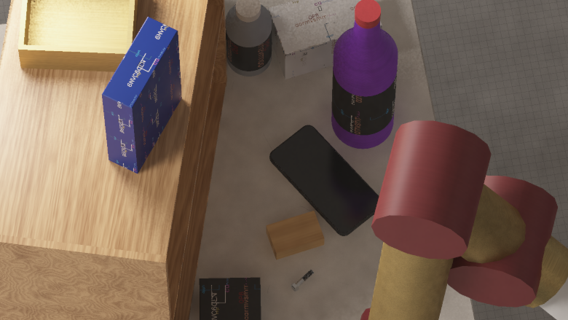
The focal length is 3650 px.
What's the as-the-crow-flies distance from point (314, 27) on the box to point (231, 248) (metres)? 0.29 meters
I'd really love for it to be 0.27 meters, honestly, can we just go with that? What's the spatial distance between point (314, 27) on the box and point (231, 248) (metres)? 0.29 meters
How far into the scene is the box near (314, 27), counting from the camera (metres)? 4.42 meters
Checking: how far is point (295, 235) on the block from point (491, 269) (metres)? 0.62 meters
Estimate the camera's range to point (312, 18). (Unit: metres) 4.43 meters
